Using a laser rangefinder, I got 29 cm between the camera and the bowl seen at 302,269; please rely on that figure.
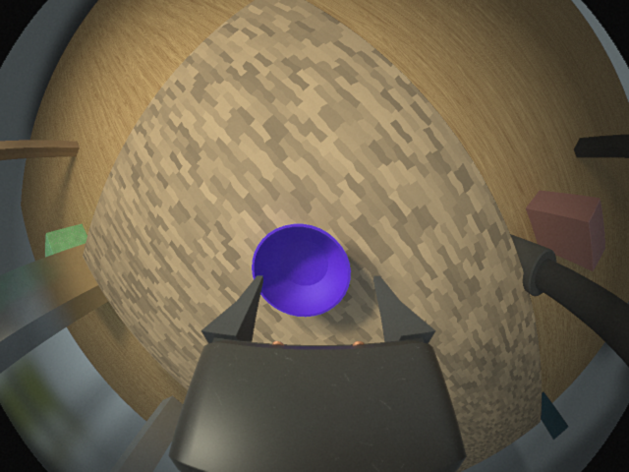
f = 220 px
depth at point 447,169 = 24.5 cm
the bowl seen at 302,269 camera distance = 29 cm
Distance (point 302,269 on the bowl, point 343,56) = 29.5 cm
